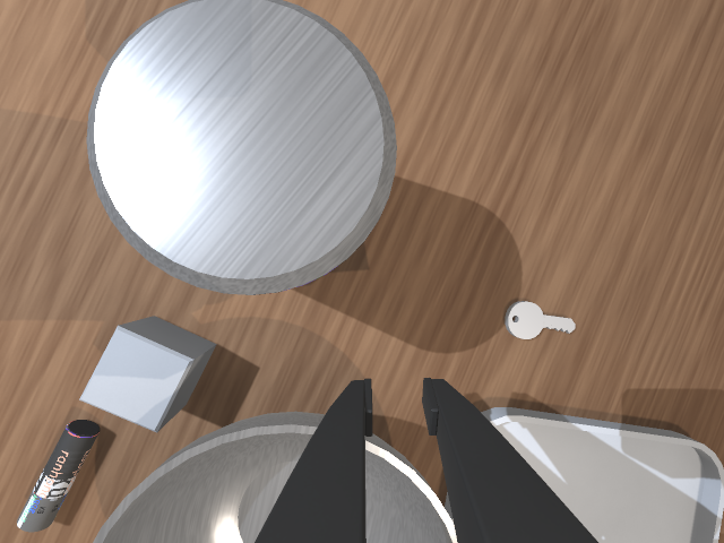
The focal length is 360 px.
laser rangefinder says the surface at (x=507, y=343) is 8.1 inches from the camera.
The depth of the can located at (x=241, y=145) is 3.3 inches.
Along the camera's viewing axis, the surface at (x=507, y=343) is 8.1 inches out.
